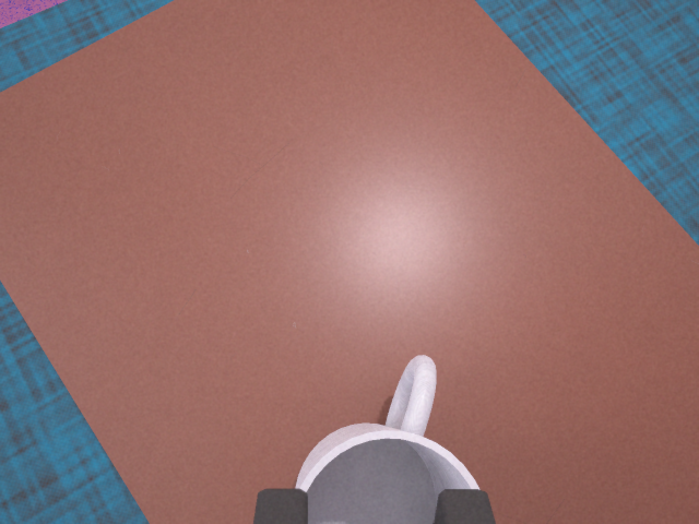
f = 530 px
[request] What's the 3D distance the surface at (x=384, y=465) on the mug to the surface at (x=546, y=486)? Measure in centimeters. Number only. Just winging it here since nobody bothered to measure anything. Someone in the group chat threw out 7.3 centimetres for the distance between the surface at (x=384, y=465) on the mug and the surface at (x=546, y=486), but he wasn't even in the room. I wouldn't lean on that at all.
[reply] 9.2
